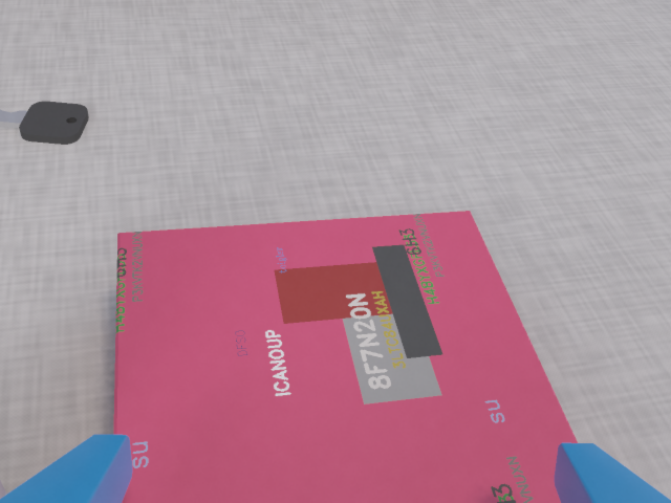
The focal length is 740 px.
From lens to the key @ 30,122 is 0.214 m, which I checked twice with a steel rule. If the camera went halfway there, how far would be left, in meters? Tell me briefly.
Going by the figure you gave, it's 0.107 m.
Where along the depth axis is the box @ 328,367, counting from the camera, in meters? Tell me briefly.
The depth is 0.134 m.
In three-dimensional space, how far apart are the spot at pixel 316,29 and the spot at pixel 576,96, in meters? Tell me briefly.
Straight line: 0.097 m.
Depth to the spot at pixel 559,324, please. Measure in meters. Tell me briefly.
0.181 m from the camera.
